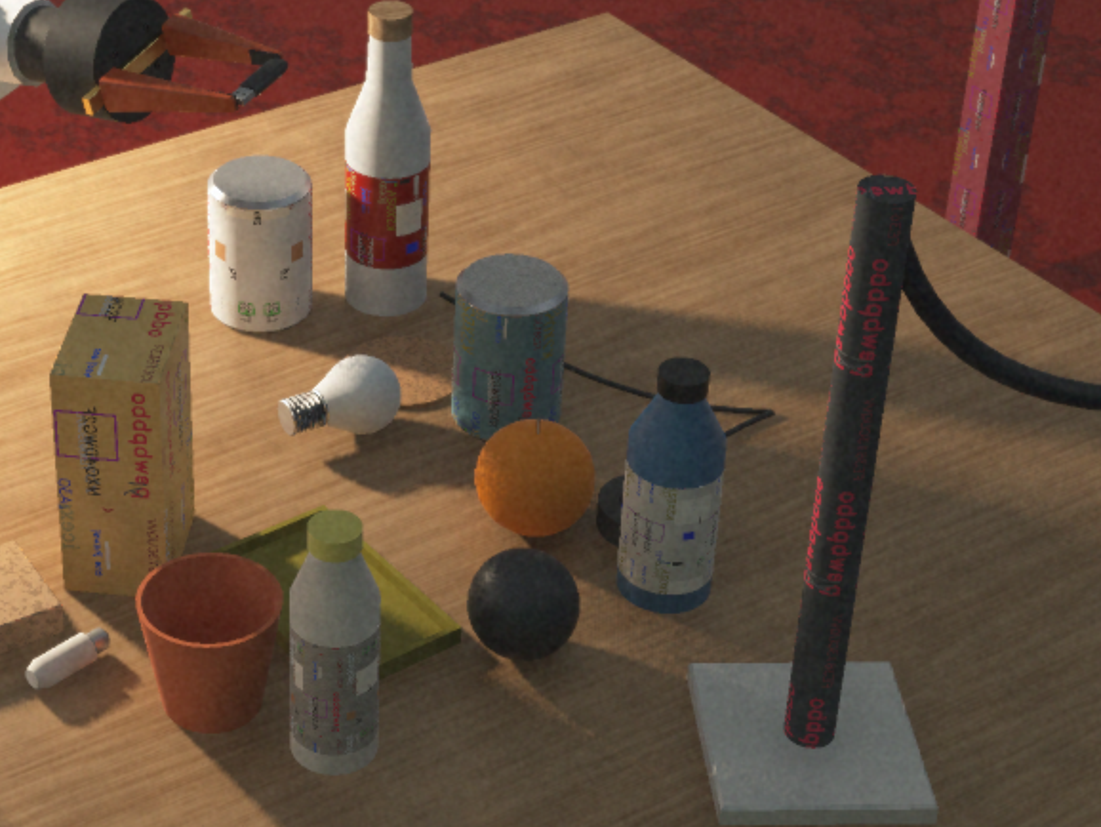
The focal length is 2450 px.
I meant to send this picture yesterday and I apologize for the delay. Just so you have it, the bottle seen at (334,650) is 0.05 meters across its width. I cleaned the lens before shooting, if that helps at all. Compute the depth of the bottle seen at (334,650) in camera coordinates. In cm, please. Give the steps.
True span = 5.0 cm (from the question)
Edge pixels: (290, 642), (378, 642)
Span in pixels = 378 − 290 = 88 px
Depth = focal length × true span ÷ span in pixels = 2450 × 5.0 ÷ 88 = 139.2 cm
